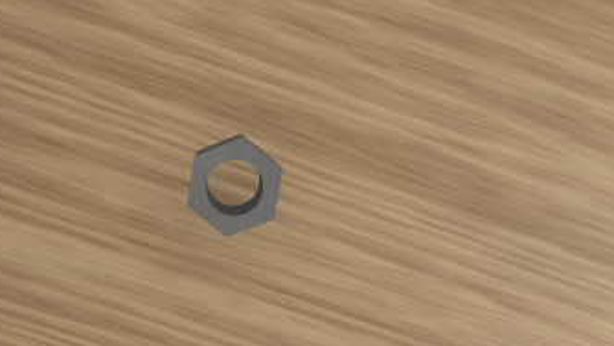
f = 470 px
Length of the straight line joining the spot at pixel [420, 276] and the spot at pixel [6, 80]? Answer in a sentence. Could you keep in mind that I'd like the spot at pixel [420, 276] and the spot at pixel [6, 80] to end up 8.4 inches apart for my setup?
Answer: Measured in 3D, the distance from the spot at pixel [420, 276] to the spot at pixel [6, 80] is 8.6 inches.
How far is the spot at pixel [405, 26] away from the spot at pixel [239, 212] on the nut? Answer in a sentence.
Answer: The direct distance between the spot at pixel [239, 212] on the nut and the spot at pixel [405, 26] works out to 4.3 inches.
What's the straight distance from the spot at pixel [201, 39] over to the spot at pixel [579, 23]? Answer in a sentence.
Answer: The 3D distance between the spot at pixel [201, 39] and the spot at pixel [579, 23] comes to 6.6 inches.
